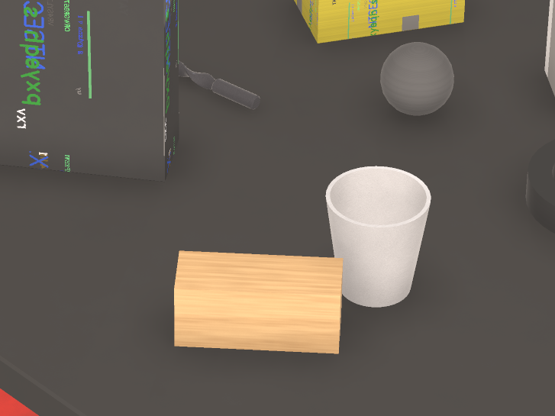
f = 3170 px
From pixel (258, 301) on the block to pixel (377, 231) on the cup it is 0.1 meters.
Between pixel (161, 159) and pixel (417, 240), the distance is 0.24 meters.
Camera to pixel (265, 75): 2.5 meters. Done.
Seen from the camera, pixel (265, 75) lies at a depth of 2.5 meters.
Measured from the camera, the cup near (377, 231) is 2.21 meters away.
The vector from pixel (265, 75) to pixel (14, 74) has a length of 0.24 meters.
